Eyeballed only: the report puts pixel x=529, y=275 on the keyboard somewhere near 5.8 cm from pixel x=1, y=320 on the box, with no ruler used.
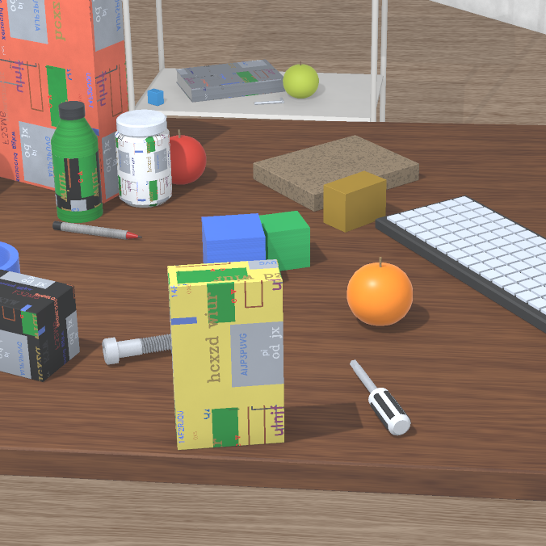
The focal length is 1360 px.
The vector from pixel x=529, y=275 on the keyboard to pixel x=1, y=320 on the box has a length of 54.2 cm.
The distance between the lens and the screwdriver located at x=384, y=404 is 118.8 cm.
